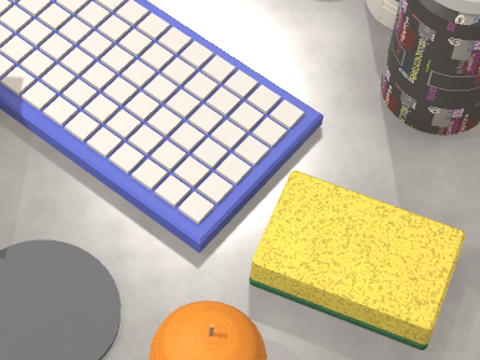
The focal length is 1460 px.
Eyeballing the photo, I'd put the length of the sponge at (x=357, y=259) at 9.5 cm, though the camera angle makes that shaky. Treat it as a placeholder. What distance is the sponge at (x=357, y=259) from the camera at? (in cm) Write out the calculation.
Actual size: about 11.2 cm
Endpoints: (266, 227), (445, 291)
Size in the image = sqrt((445 - 266)^2 + (291 - 227)^2) = 190 px
Depth = focal length * actual size / size in the image = 1460 * 11.2 / 190 = 86.1 cm
